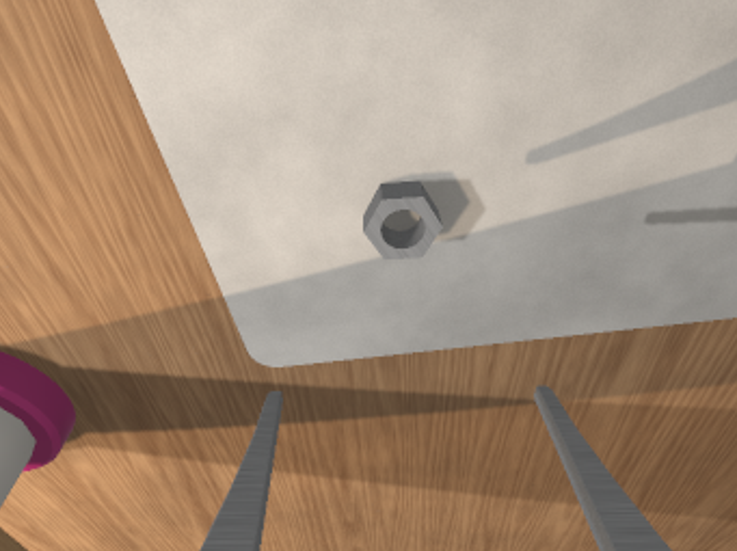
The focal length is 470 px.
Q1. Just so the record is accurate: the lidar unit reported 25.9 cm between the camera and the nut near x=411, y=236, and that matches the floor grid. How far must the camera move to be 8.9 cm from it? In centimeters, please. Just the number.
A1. 17

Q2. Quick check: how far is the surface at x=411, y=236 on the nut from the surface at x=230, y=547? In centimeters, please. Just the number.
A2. 18.3

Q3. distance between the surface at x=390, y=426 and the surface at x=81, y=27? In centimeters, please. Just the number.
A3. 31.6

